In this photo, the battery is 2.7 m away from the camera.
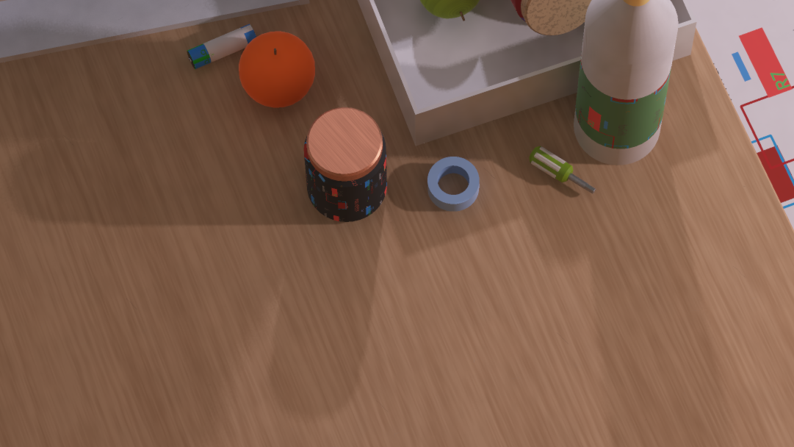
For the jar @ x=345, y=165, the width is 0.07 m.
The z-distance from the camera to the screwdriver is 2.66 m.
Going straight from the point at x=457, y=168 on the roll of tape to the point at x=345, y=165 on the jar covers 0.14 m.
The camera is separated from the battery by 2.7 m.
